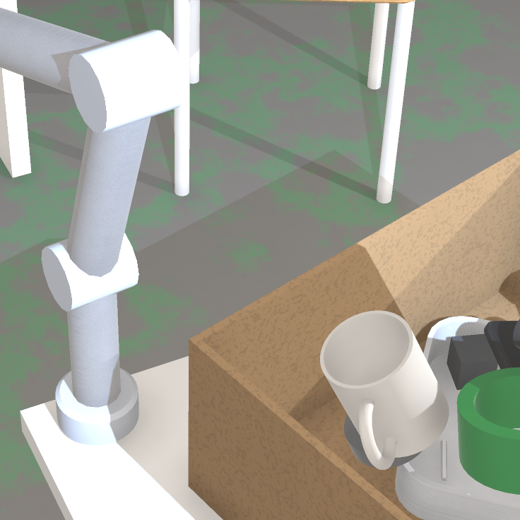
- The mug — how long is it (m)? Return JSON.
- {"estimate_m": 0.117}
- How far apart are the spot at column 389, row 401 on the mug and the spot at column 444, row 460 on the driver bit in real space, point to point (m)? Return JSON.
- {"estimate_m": 0.146}
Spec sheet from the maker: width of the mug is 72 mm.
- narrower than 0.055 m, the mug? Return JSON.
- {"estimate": false}
